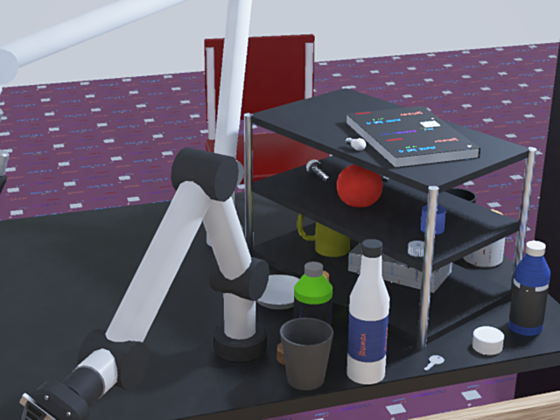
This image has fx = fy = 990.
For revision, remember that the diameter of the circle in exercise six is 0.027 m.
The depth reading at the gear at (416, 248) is 1.6 m.
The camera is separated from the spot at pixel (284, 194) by 1.83 m.
